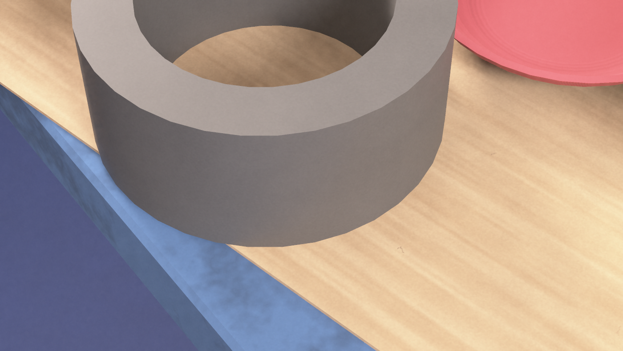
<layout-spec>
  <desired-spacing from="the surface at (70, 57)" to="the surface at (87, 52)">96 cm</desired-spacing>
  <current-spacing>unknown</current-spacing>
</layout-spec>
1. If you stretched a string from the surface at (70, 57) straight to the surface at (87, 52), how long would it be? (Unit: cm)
7 cm
